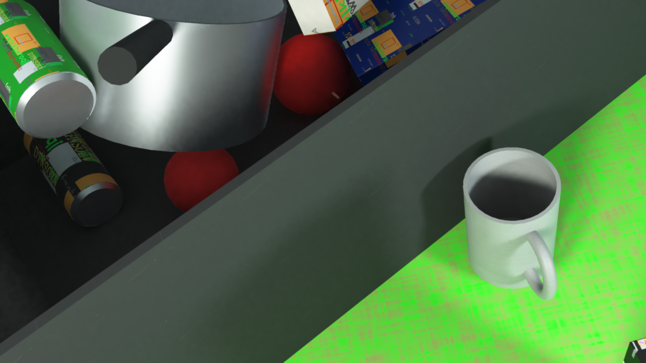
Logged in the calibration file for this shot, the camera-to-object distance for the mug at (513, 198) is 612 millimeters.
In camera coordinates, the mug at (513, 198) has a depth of 612 millimeters.
